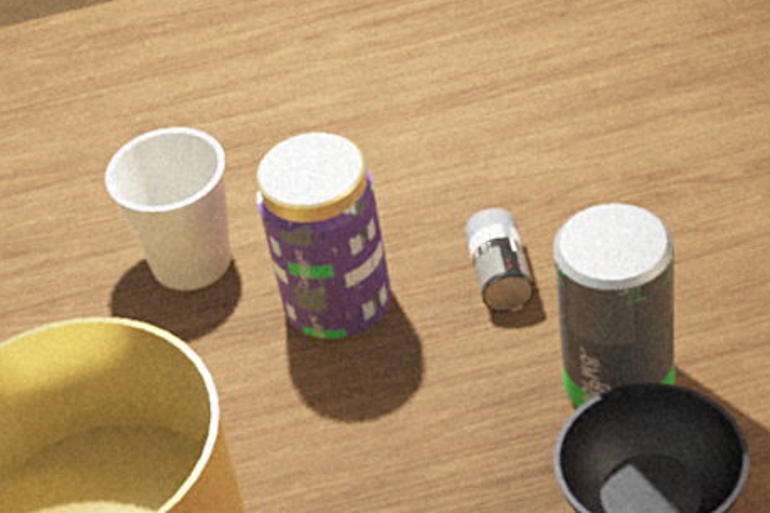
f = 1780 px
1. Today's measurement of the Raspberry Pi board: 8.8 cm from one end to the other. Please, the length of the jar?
12.9 cm
